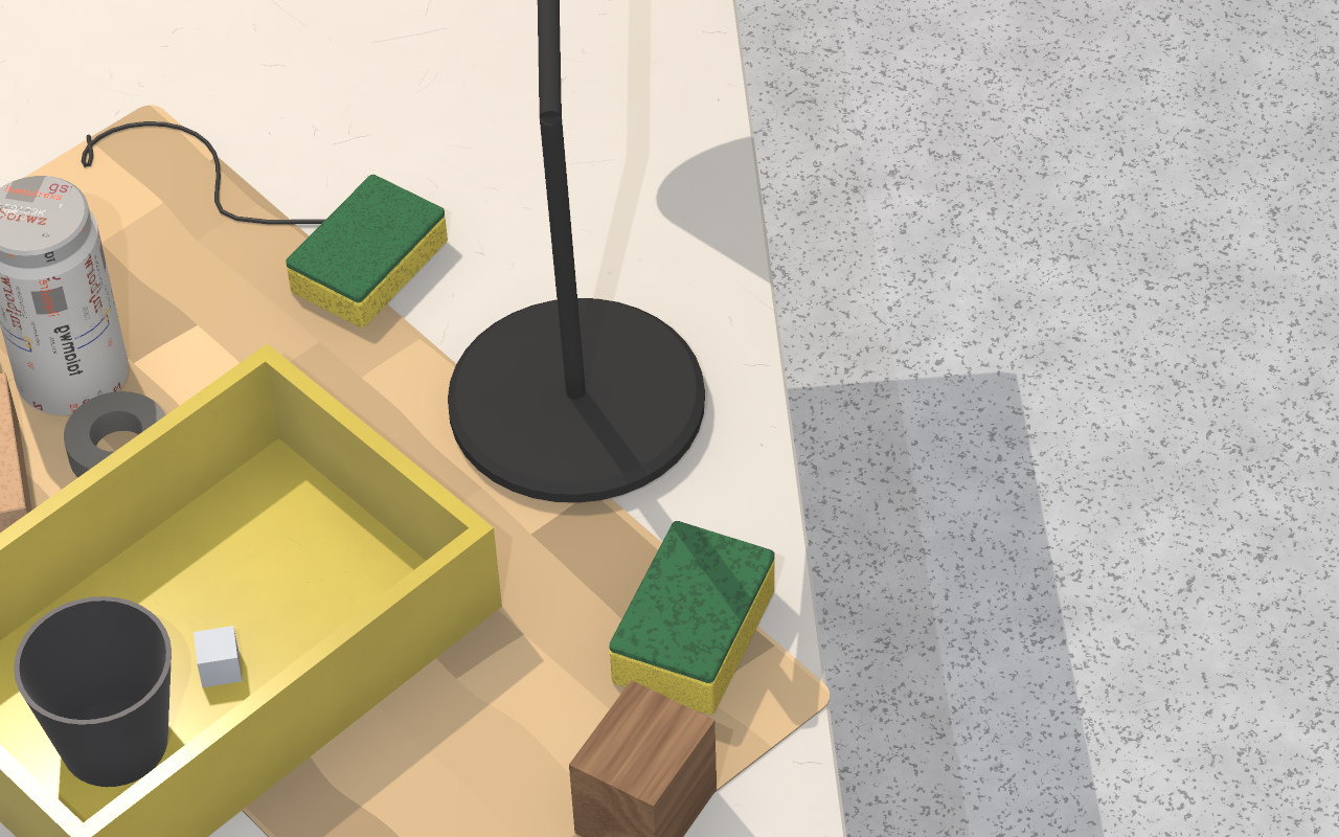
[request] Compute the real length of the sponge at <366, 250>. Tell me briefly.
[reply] Maybe 0.3 feet.
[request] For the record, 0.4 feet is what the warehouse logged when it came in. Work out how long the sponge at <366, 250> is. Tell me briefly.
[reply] 0.4 feet, as you mentioned.
